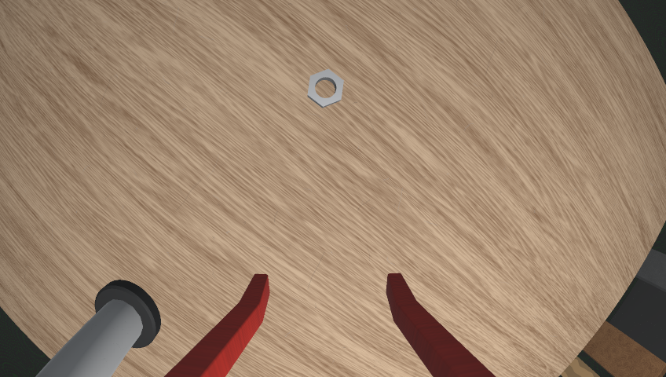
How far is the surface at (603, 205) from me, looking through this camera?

14.5 inches.

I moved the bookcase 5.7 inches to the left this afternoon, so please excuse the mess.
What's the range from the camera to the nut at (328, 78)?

11.9 inches.

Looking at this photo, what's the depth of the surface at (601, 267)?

15.2 inches.

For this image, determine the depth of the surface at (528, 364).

15.9 inches.

